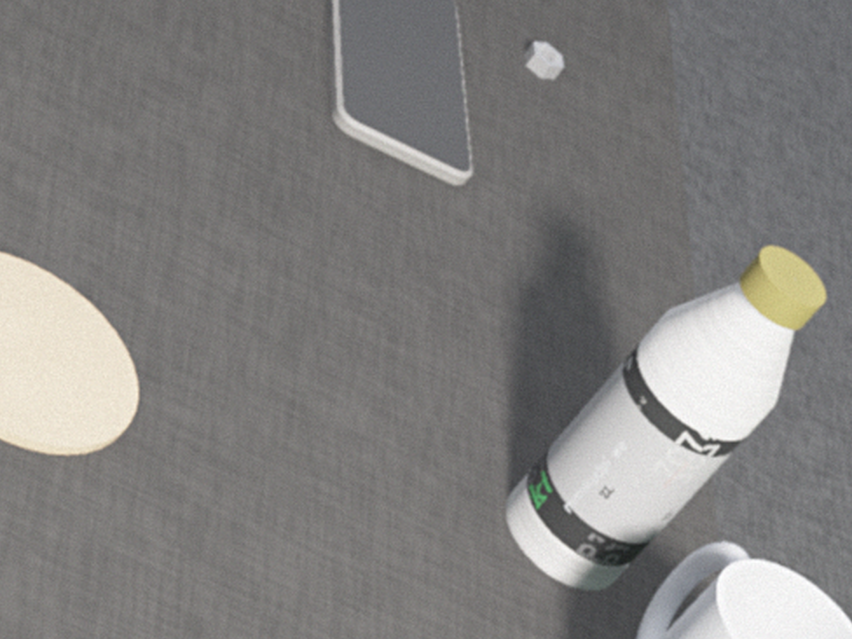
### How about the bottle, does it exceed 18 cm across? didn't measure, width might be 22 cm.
no

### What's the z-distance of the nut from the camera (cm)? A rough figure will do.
Somewhere near 146 cm.

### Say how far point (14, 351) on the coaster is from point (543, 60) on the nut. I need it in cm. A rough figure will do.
Roughly 44 cm in a straight line.

